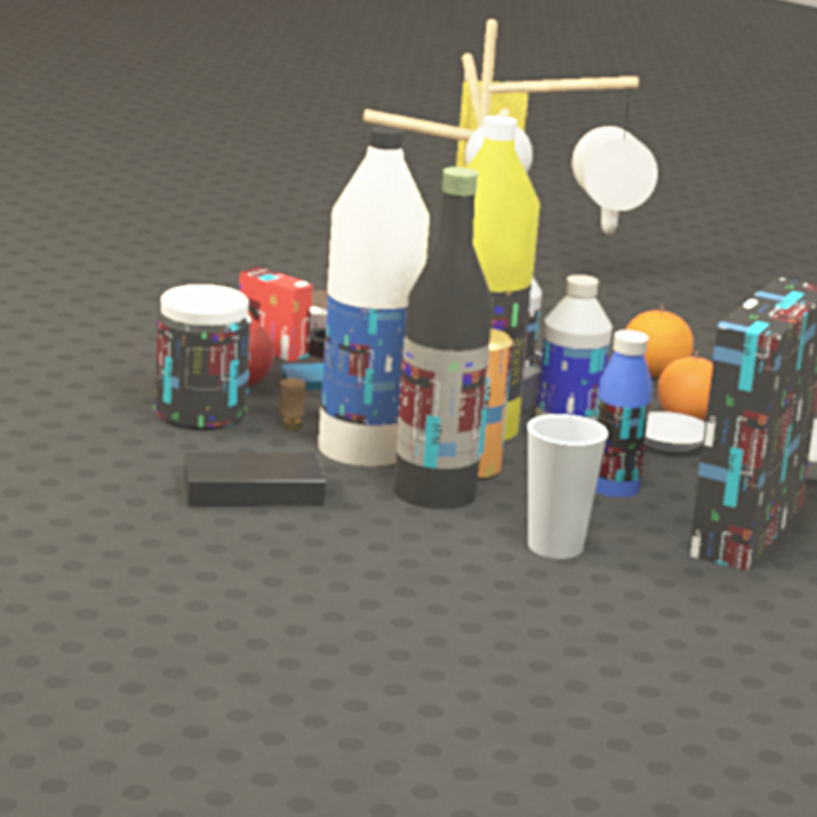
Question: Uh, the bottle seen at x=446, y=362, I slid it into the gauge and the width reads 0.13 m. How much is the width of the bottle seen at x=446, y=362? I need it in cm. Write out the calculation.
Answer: True span = 13.0 cm (given)
Answer: 13.0 cm
